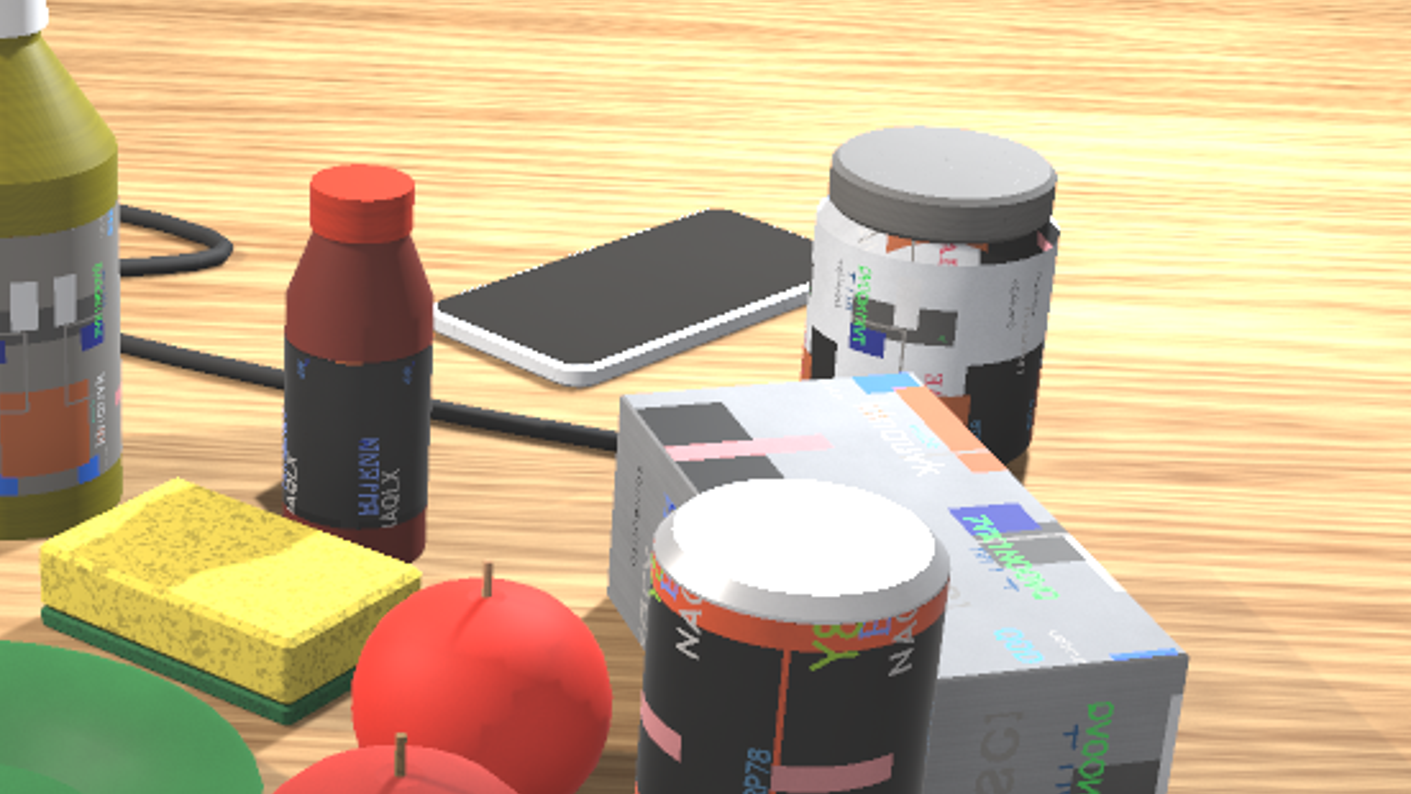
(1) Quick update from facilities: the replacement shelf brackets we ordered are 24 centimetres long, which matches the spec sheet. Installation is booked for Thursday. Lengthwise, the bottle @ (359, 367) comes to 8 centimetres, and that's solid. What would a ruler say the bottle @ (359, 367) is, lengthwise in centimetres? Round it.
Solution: 8 centimetres.
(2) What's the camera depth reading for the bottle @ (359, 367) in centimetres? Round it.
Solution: The depth is 66 centimetres.
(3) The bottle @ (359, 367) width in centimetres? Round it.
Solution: 3 centimetres
